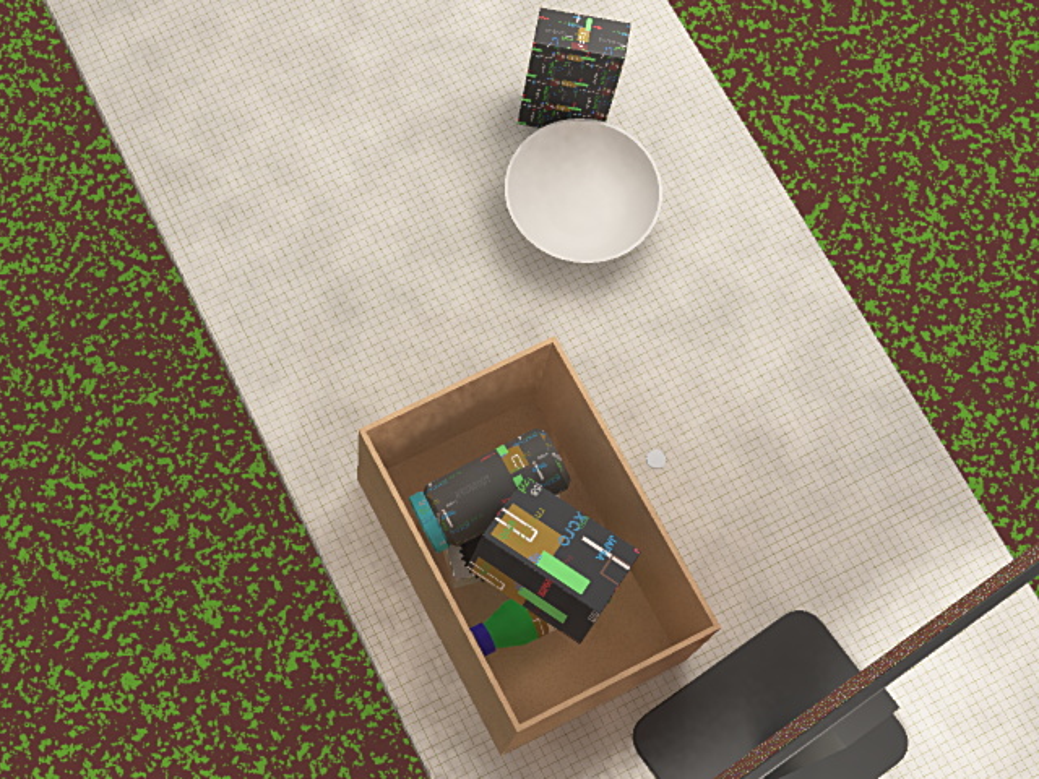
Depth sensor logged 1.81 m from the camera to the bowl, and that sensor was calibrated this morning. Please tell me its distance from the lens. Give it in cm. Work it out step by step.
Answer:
Distance from the camera ≈ 181.0 cm (from the question)
So the depth is 181.0 cm.
